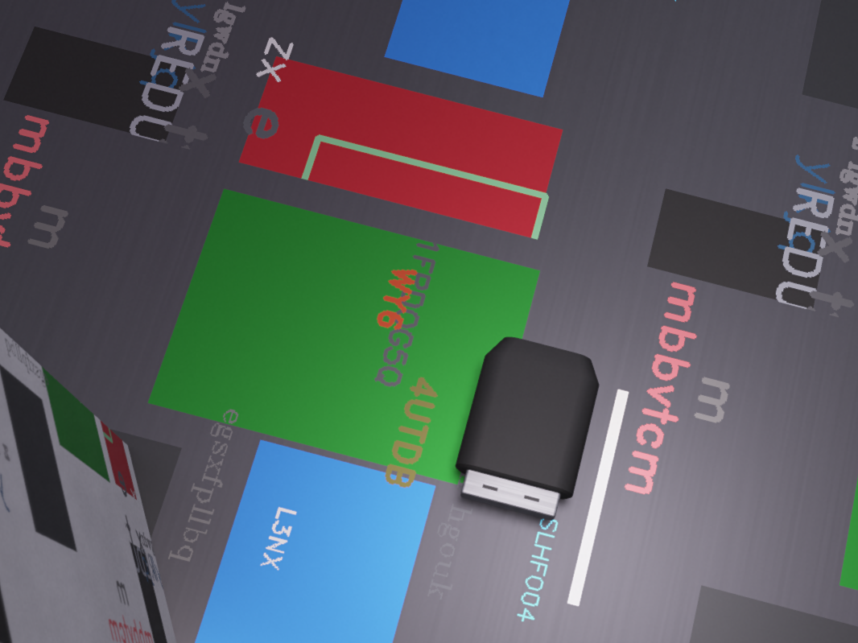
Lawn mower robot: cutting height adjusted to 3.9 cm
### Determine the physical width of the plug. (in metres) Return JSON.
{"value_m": 0.031}

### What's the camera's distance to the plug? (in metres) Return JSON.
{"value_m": 0.331}

